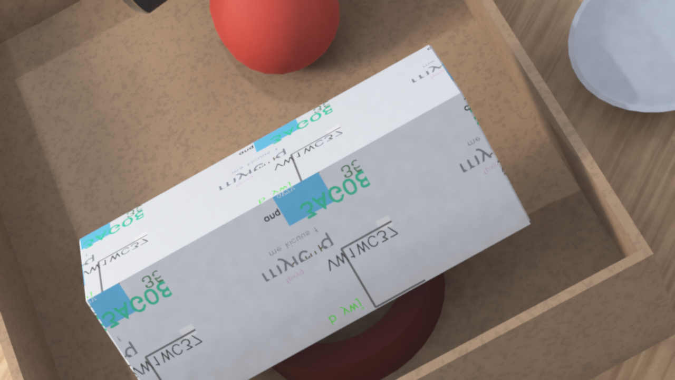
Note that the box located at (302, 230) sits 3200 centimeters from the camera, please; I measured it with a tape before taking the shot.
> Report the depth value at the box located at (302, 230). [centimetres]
I think there's been a mix-up: it looks like 91 centimeters, not 3200 centimeters.
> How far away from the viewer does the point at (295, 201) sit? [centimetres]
approx. 90 centimeters
